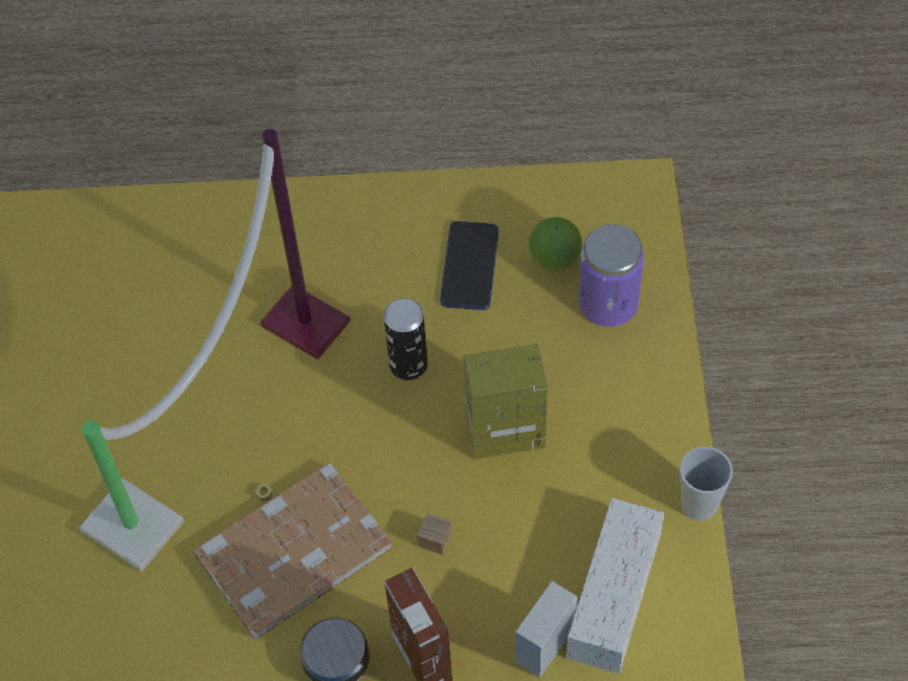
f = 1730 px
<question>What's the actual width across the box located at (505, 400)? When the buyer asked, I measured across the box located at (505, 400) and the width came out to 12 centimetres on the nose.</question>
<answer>12 centimetres</answer>
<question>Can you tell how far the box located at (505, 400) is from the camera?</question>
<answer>252 centimetres</answer>
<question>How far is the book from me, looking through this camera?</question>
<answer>256 centimetres</answer>
